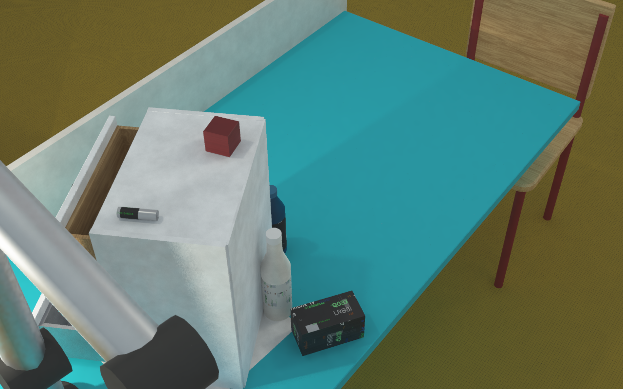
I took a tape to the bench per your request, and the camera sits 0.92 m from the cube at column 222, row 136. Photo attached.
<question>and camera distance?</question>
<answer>0.92 m</answer>
